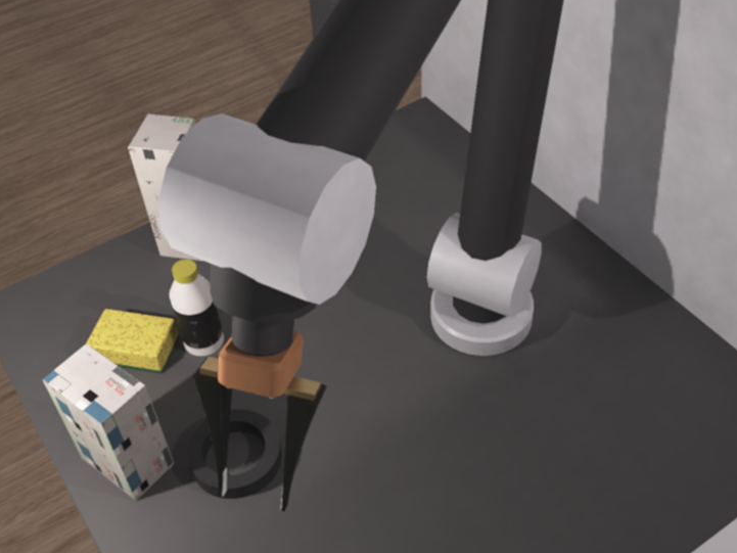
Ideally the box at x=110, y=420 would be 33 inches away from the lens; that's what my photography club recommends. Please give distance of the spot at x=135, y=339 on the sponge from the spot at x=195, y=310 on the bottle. 4.1 inches.
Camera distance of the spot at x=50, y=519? 81.2 inches.
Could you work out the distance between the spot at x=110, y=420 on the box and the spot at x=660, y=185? 28.7 inches.
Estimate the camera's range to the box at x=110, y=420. 39.6 inches.
